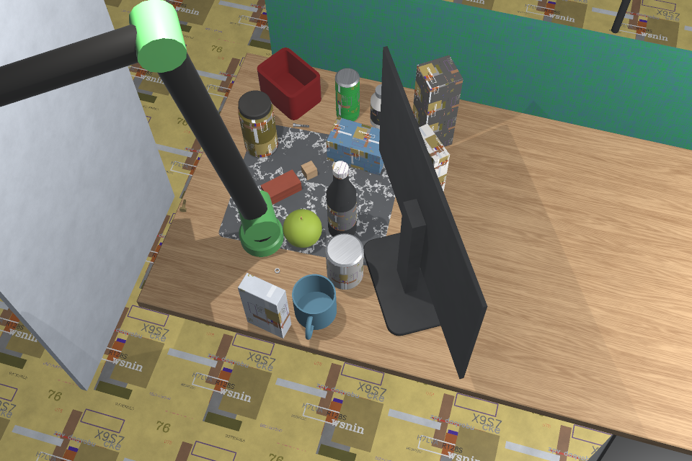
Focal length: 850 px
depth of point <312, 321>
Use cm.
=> approximately 164.5 cm
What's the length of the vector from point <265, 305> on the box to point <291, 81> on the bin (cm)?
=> approximately 64.5 cm
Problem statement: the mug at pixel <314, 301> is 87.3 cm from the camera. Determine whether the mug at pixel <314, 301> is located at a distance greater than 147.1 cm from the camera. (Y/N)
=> N
